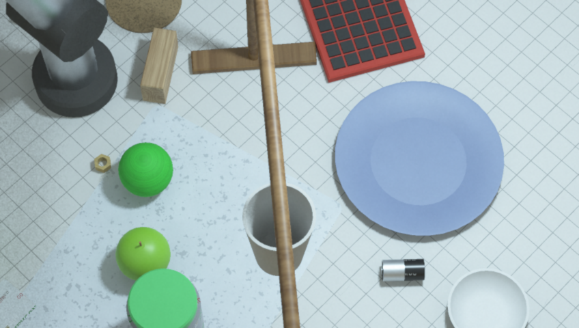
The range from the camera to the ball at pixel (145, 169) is 1.7 m.
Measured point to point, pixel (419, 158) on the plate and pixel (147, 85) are 0.4 m apart.
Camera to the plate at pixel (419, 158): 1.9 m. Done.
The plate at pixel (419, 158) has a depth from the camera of 1.9 m.
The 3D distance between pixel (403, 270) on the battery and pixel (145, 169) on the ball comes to 0.4 m.
